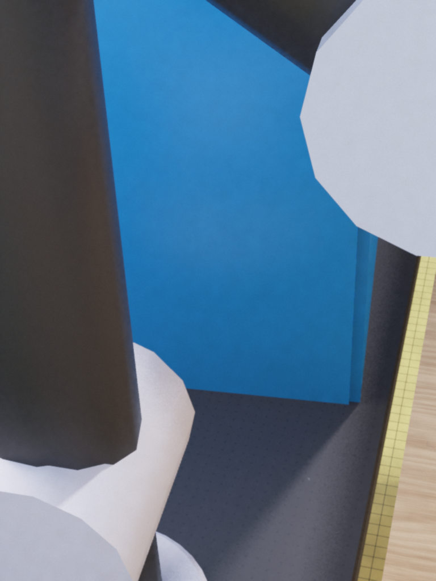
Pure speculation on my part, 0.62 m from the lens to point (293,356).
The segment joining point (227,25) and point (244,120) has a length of 0.06 m.
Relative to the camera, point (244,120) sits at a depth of 0.64 m.
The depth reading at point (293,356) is 0.76 m.
